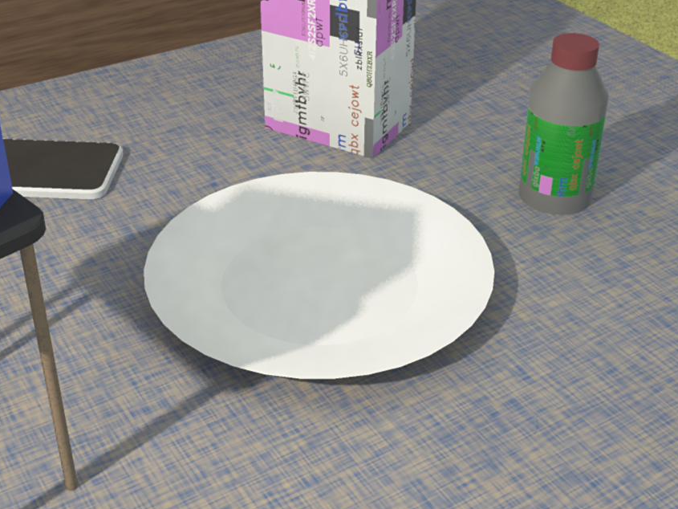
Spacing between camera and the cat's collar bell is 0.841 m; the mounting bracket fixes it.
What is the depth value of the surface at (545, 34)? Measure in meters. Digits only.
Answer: 1.006
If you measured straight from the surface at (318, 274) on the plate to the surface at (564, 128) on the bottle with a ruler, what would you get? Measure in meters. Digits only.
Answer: 0.19
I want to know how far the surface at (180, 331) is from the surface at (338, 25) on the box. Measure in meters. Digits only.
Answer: 0.269
